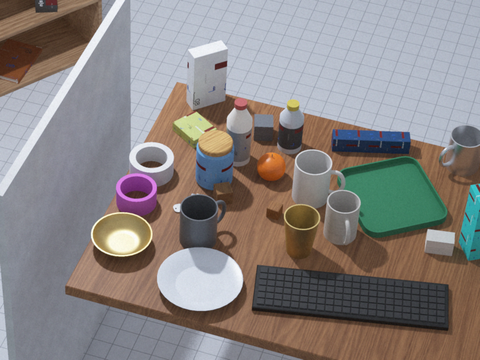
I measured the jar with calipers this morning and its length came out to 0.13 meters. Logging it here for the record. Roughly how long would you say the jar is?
0.13 meters

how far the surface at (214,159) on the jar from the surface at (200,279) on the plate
0.31 meters

